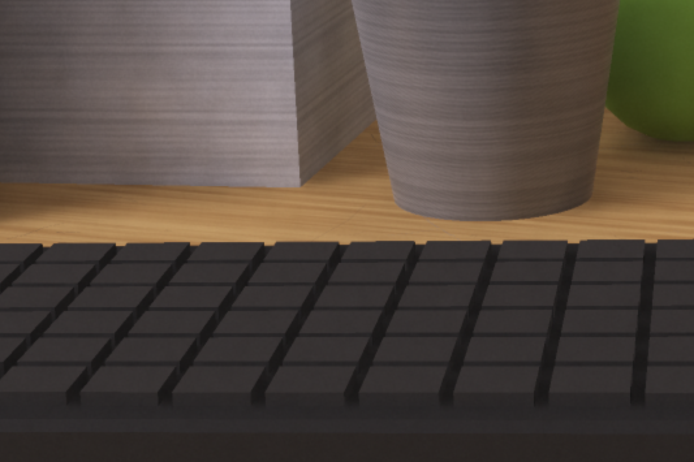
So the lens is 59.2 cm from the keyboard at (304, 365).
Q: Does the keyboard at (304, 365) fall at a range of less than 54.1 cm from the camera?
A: No.
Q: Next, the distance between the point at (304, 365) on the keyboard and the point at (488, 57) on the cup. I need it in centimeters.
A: About 21.5 cm.
